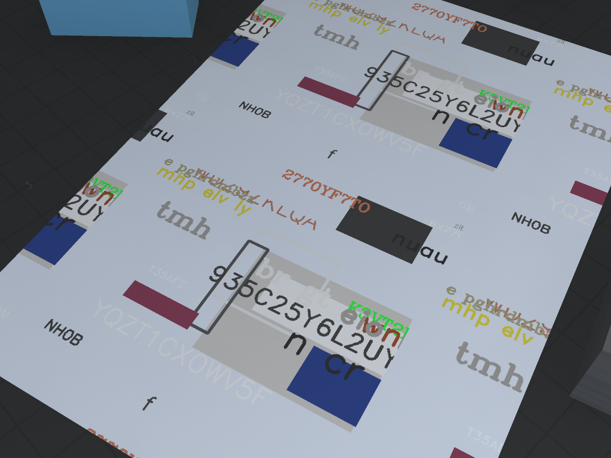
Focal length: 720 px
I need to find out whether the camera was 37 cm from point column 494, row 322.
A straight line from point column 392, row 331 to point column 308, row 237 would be 5.6 cm long.
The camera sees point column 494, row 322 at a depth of 28.8 cm.
